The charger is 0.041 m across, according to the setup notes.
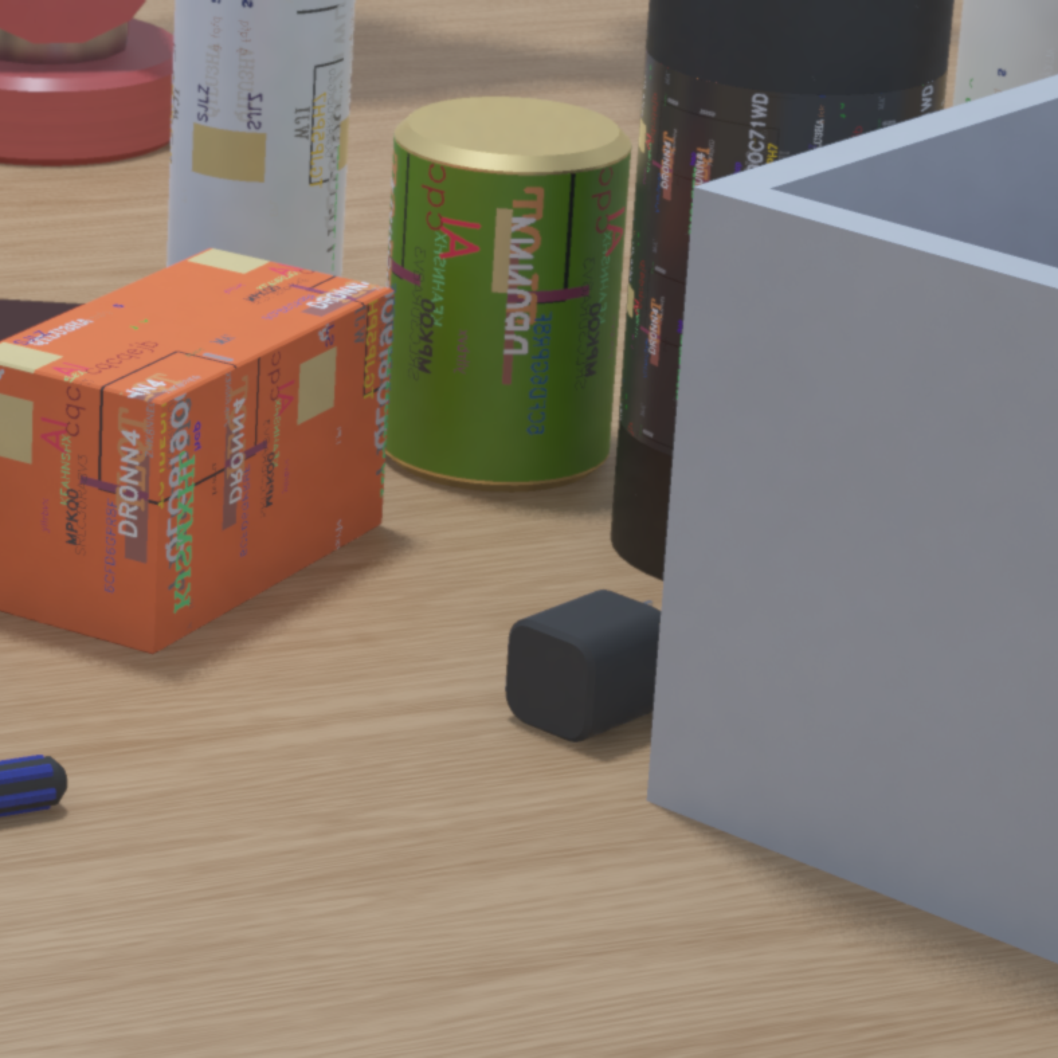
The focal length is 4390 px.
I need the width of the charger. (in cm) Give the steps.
Actual size = 4.1 cm (from the question)
No estimate is needed, so the answer is 4.1 cm.
